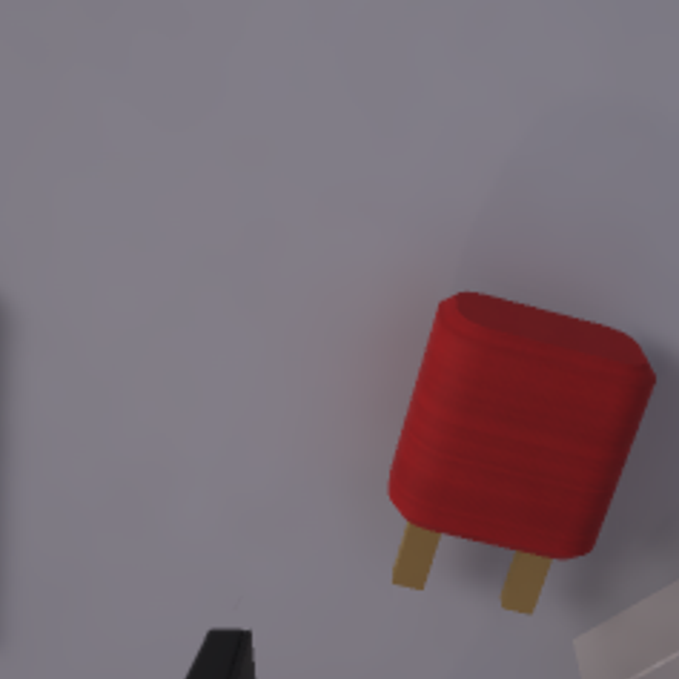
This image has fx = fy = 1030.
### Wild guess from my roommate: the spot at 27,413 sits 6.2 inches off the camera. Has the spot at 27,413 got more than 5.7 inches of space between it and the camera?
Yes

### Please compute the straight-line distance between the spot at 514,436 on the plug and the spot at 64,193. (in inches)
~3.6 inches

